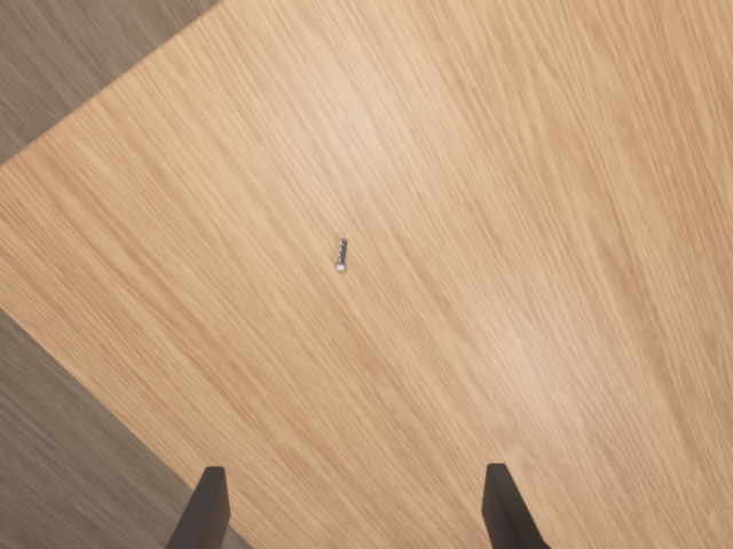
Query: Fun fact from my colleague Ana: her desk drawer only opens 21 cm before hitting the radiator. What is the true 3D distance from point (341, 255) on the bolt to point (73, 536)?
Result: 191.4 cm
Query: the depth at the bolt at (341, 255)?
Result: 33.5 cm
